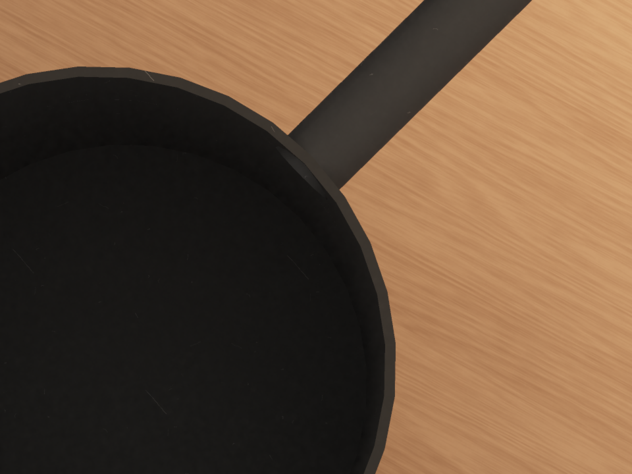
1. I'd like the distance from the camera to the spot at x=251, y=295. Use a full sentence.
Relative to the camera, the spot at x=251, y=295 sits at a depth of 64 centimetres.
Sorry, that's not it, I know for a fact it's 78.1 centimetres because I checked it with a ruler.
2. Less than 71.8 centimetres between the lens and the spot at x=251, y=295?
no
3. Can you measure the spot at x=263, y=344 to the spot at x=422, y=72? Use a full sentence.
In the real scene, the spot at x=263, y=344 and the spot at x=422, y=72 are separated by 15.6 centimetres, point to point.
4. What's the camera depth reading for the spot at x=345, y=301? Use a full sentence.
In camera coordinates, the spot at x=345, y=301 has a depth of 78.1 centimetres.
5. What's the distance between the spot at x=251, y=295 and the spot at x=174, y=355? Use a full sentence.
The 3D distance between the spot at x=251, y=295 and the spot at x=174, y=355 comes to 3.9 centimetres.
